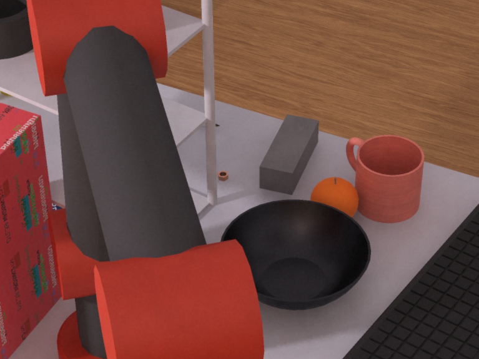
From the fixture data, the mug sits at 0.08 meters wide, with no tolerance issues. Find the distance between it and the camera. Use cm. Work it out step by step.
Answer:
True span = 8.0 cm, as given
Edge pixels: (355, 181), (421, 176)
Span in pixels = √((421 - 355)² + (181 - 176)²) = 66 px
Focal length ≈ 1340 px
Depth = focal length · true span / span in pixels = 1340 · 8.0 / 66 = 162.4 cm
